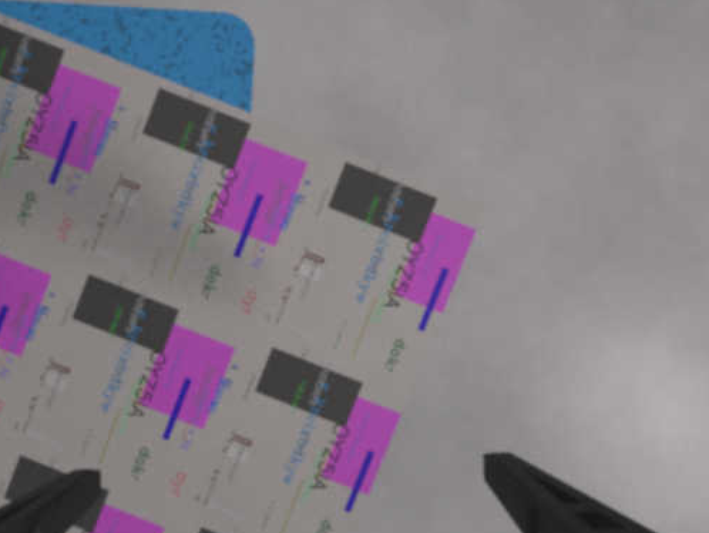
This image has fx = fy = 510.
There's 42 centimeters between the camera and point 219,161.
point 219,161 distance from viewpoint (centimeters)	42
